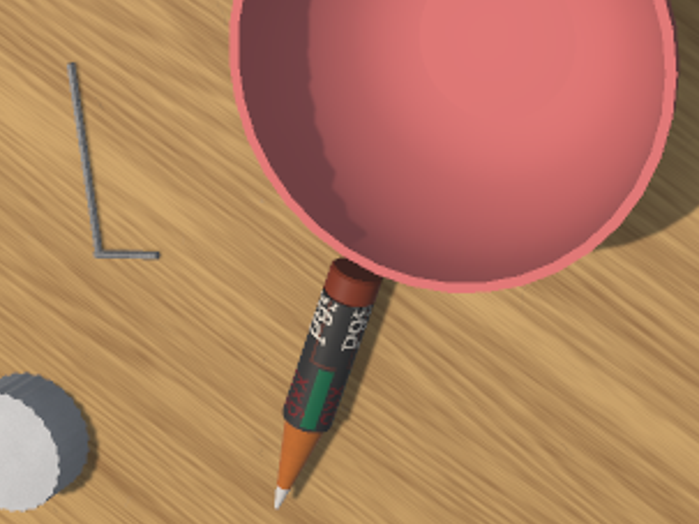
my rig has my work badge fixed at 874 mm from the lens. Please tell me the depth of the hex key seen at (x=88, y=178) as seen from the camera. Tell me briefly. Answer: The hex key seen at (x=88, y=178) sits about 496 mm away.
